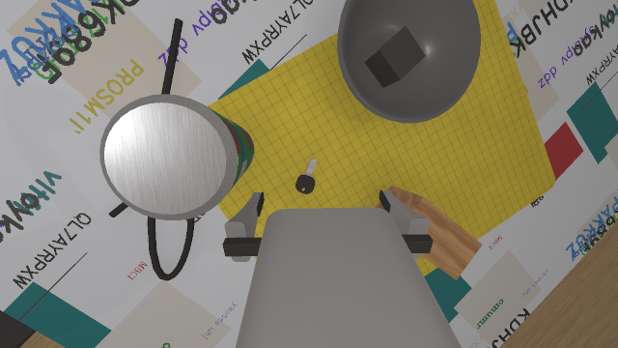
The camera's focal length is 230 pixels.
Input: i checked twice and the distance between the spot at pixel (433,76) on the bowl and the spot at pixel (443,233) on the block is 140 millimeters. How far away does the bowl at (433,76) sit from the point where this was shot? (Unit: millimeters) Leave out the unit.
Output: 212
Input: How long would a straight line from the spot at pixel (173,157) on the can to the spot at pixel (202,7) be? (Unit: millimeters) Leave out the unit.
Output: 168
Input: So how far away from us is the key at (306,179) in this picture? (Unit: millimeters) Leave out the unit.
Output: 216
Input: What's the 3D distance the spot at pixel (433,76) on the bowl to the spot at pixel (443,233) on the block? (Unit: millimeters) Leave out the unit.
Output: 140
